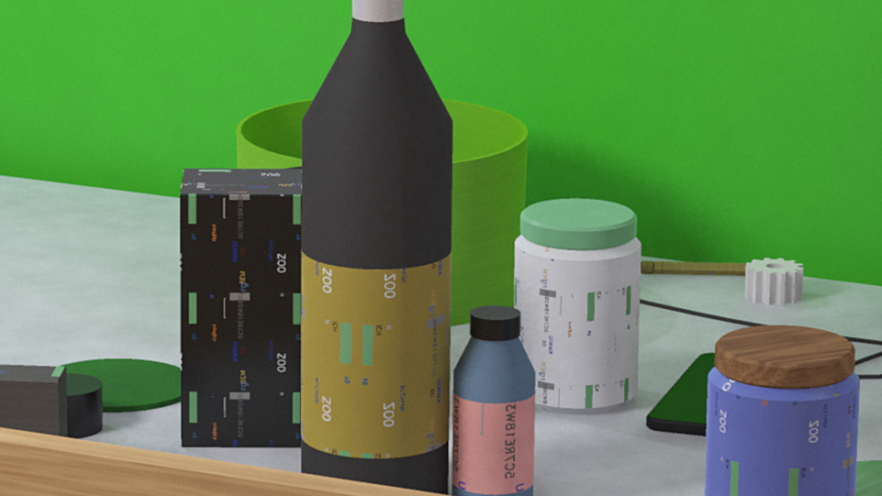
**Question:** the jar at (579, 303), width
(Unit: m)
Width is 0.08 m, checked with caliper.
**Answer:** 0.08 m.

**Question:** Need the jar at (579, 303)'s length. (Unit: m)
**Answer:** 0.14 m.

